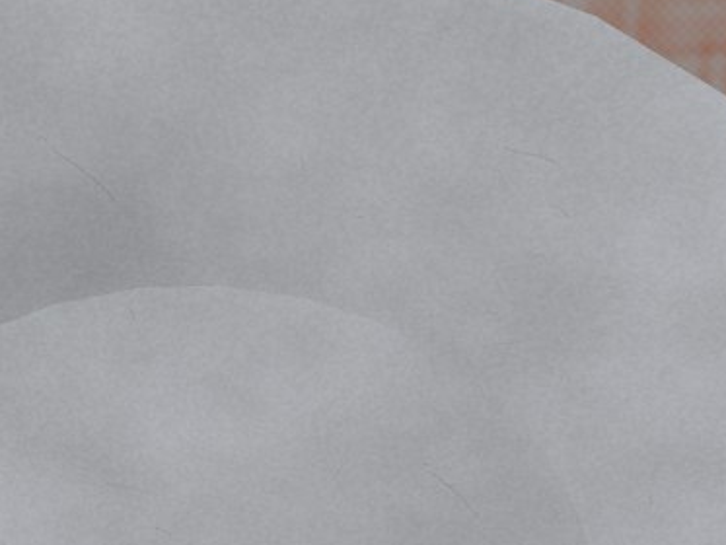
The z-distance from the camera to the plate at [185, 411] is 7.1 inches.
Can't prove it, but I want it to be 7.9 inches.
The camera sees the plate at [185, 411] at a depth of 7.1 inches.
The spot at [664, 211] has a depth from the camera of 6.5 inches.
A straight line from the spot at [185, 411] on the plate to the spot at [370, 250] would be 1.6 inches long.
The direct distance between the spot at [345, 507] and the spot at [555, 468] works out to 1.4 inches.
